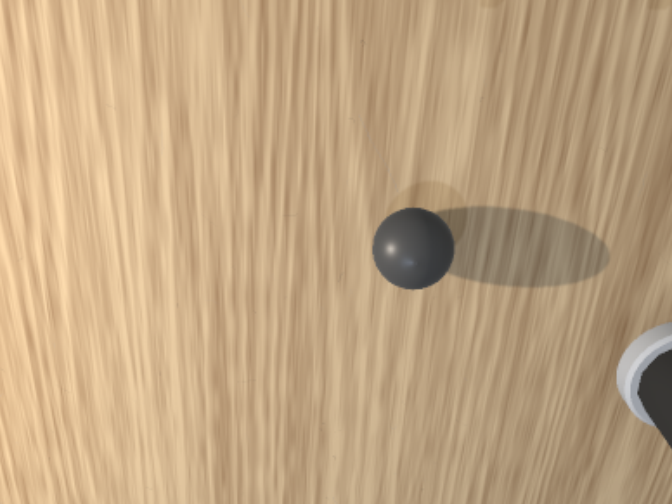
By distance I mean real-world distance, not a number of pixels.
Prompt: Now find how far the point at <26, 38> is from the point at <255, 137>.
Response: ~0.159 metres

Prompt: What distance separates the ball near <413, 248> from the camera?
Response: ~0.347 metres

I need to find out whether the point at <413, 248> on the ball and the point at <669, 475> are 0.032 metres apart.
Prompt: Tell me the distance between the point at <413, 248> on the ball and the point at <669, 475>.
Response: ~0.333 metres

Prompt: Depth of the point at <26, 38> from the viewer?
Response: ~0.381 metres

